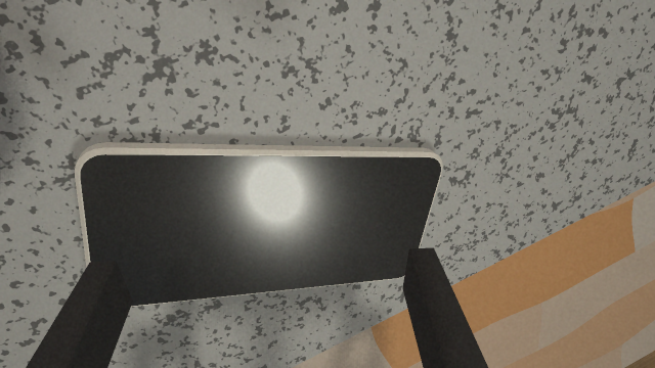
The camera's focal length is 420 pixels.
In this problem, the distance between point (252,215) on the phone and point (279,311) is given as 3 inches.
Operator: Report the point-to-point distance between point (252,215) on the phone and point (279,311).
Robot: 3 inches
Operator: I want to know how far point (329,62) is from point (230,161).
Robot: 2.4 inches
